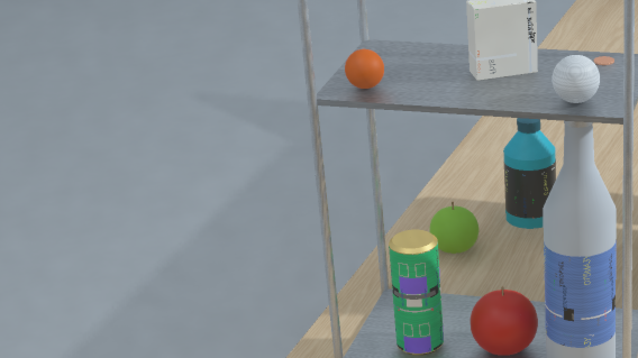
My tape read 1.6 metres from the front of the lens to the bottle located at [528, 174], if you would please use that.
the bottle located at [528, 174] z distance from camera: 1.6 metres
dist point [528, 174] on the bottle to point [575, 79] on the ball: 0.38 metres
